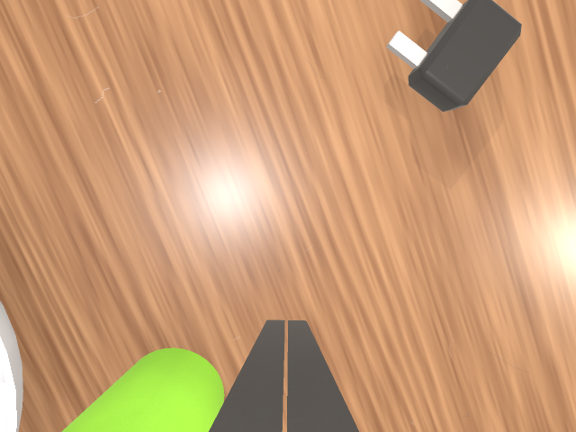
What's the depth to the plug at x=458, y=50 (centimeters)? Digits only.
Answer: 13.2
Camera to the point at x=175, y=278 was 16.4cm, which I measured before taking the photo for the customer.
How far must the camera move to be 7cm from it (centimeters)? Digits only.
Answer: 9.4
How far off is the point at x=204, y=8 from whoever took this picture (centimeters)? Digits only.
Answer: 14.7
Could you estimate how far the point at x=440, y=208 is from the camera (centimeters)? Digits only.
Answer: 15.9
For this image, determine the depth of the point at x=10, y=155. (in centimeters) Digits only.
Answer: 15.6
